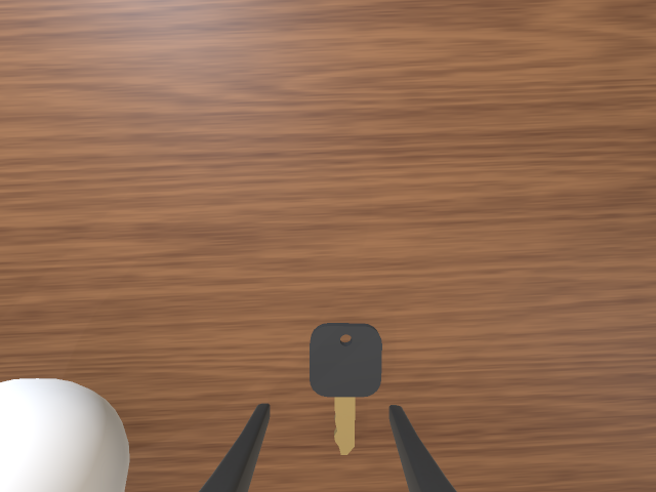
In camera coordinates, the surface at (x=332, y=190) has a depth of 4 inches.
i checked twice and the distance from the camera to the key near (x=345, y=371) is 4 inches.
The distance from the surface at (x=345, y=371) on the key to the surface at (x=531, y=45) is 4.9 inches.
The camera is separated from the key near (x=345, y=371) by 4 inches.
